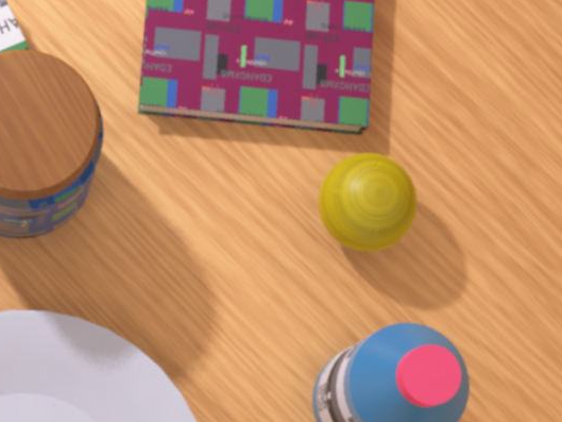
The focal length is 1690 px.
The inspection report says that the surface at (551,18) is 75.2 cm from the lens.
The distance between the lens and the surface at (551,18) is 75.2 cm.
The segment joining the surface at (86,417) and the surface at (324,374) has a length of 9.8 cm.
